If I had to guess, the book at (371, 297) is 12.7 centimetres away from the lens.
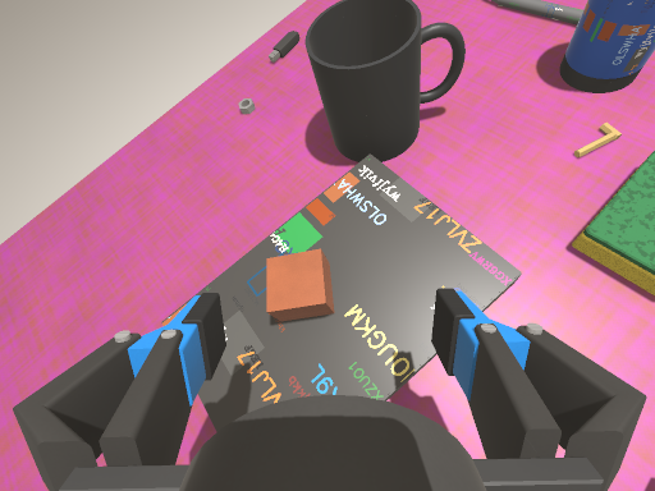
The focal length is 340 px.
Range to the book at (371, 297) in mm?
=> ~245 millimeters
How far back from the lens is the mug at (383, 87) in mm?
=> ~248 millimeters
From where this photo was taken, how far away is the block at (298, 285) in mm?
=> ~232 millimeters
